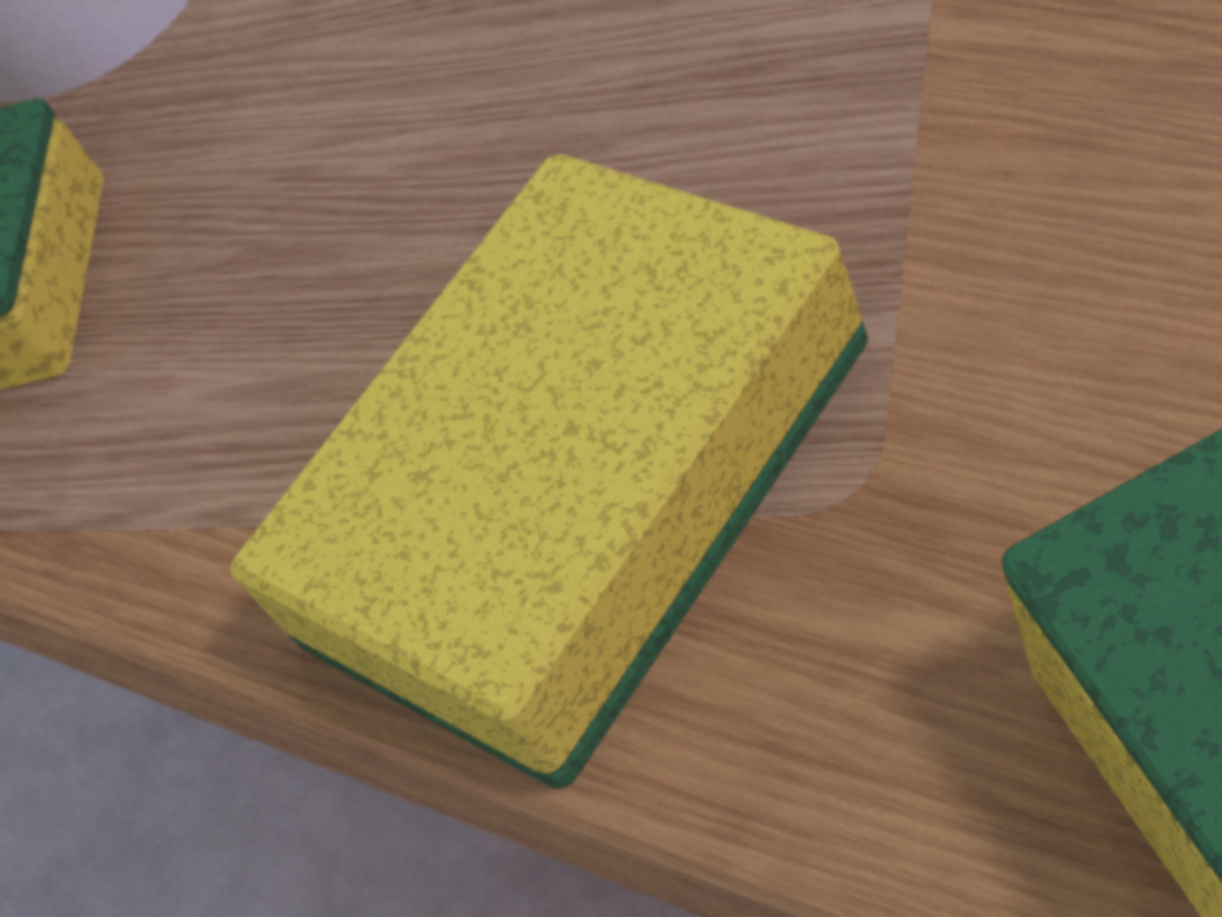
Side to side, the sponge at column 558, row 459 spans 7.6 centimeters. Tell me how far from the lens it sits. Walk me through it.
True size ~ 7.6 cm (as stated)
Endpoints: (408, 337), (728, 552)
Size in pixels = sqrt((728 - 408)**2 + (552 - 337)**2) = 386 px
Focal length ~ 1820 px
Depth = focal length * true size / size in pixels = 1820 * 7.6 / 386 = 35.8 cm
